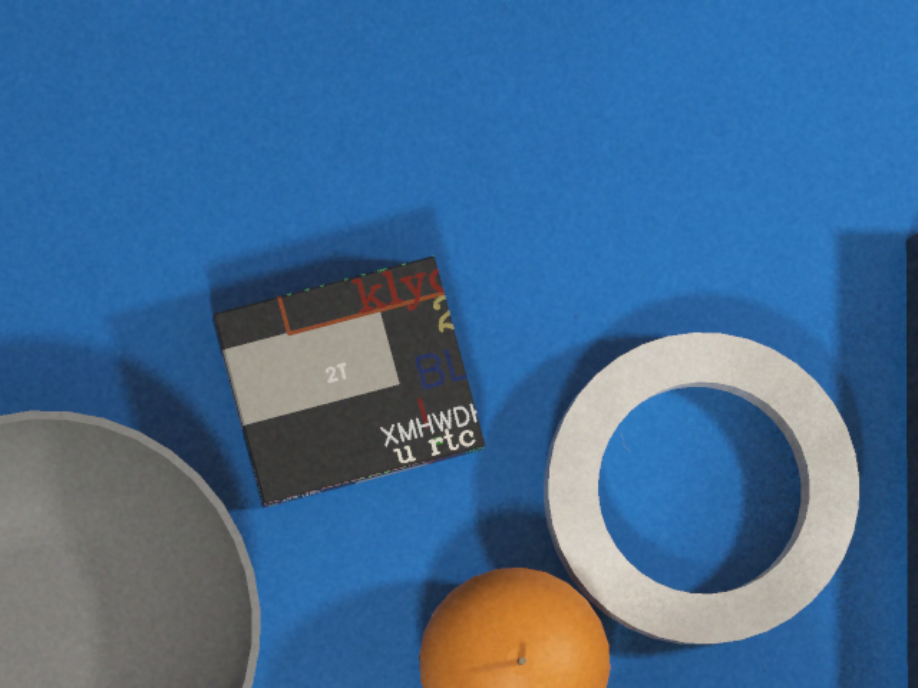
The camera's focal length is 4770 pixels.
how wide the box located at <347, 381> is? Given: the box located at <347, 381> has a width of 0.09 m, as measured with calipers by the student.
0.09 m
